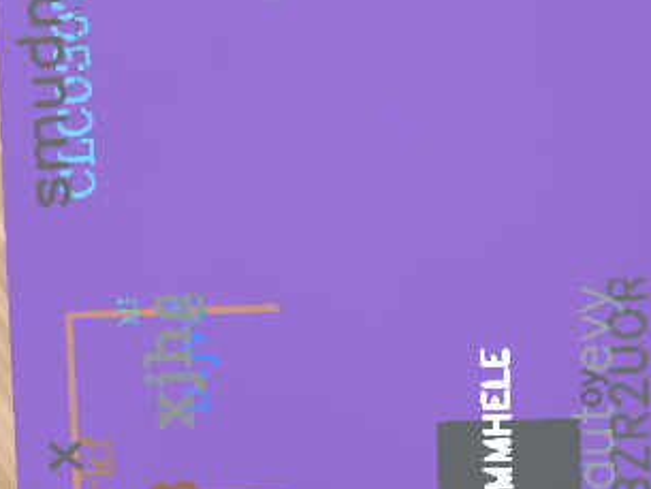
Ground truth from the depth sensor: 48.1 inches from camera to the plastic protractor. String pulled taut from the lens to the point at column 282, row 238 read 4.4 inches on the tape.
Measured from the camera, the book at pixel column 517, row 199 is 4.3 inches away.
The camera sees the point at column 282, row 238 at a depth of 4.4 inches.
